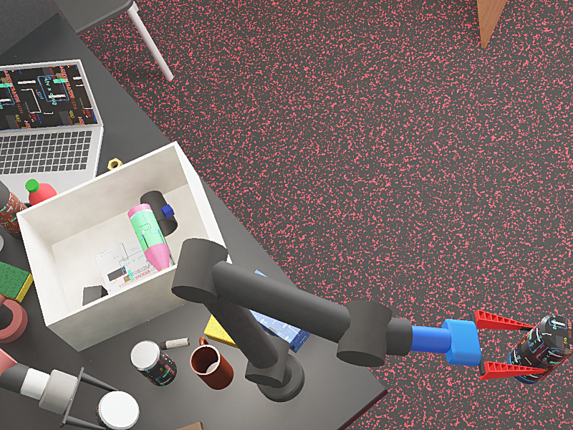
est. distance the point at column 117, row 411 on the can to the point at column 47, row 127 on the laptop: 0.86 m.
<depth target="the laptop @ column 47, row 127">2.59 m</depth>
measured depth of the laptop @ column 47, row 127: 2.59 m.
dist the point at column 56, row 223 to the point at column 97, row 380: 0.45 m.
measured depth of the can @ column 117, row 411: 2.07 m.
